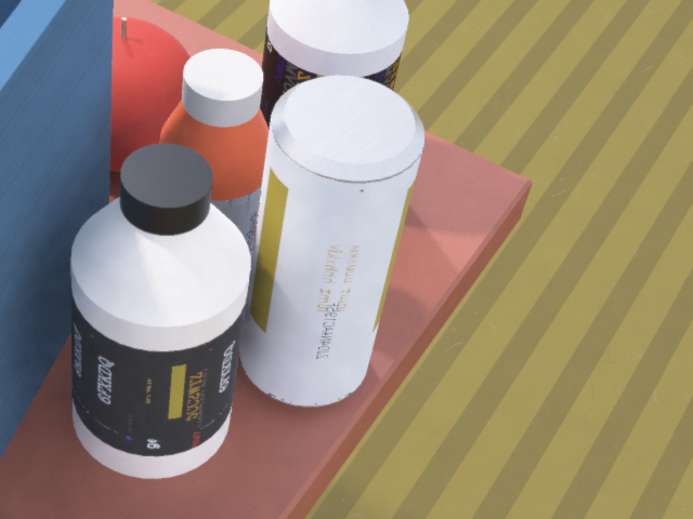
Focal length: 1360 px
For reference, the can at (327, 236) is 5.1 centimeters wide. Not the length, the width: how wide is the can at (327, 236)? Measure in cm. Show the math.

Actual size ≈ 5.1 cm, as given
There's nothing to calculate: the width is 5.1 cm.
